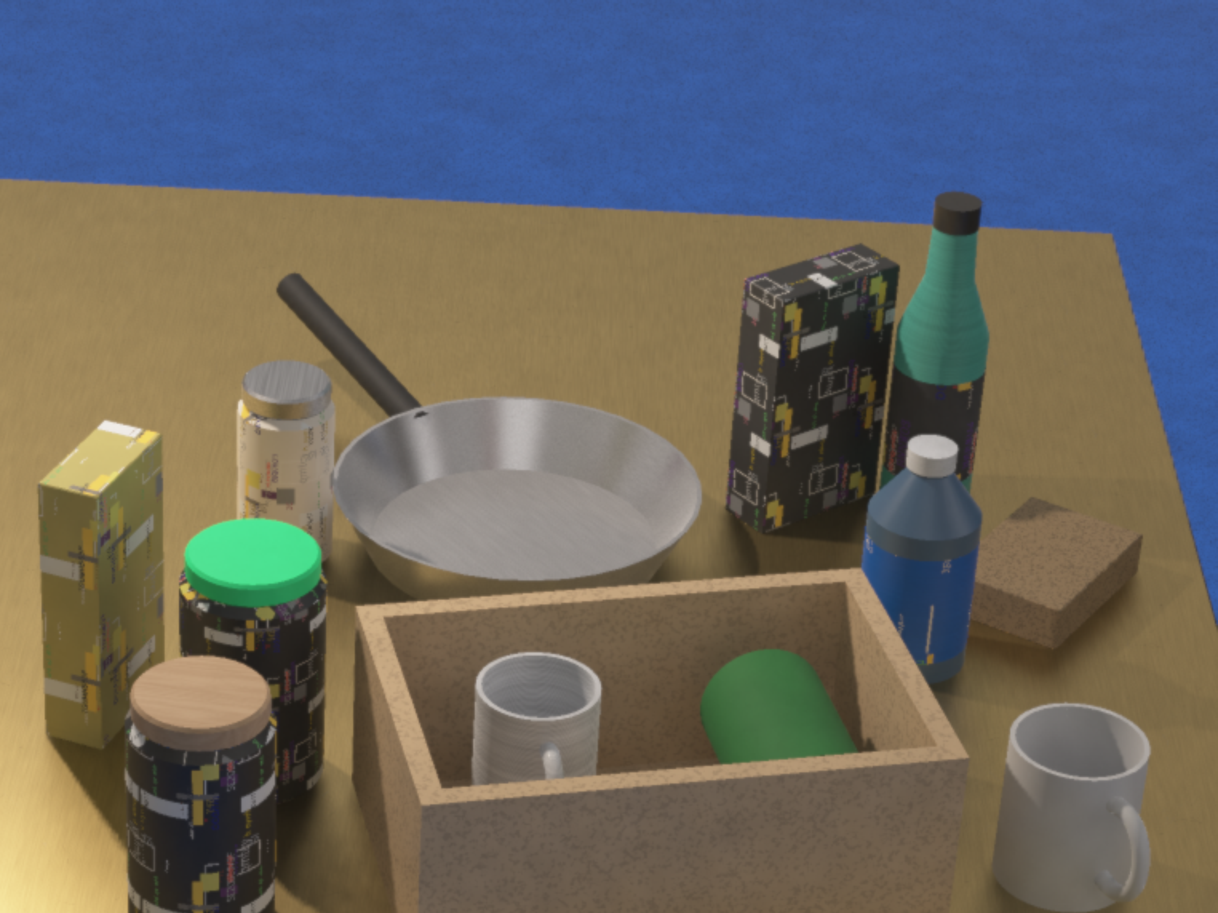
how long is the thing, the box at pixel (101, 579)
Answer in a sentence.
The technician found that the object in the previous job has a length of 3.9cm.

The longest visible dimension of the box at pixel (101, 579) is 19cm.

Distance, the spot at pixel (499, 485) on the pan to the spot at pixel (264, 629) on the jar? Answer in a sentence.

Going straight from the spot at pixel (499, 485) on the pan to the spot at pixel (264, 629) on the jar covers 43cm.

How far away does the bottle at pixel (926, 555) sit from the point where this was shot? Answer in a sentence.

Along the camera's viewing axis, the bottle at pixel (926, 555) is 213cm out.

